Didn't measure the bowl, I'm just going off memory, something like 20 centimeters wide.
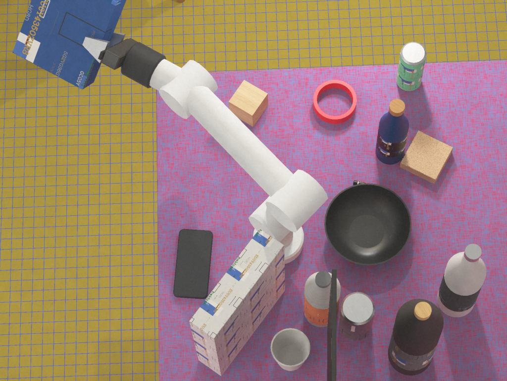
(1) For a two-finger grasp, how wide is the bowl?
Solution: 17 centimeters
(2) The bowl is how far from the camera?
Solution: 299 centimeters
